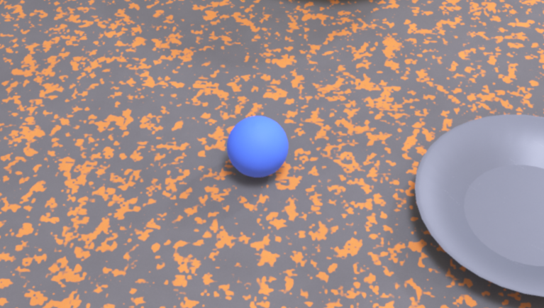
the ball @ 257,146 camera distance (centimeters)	52.5
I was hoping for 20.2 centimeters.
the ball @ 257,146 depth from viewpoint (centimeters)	52.5
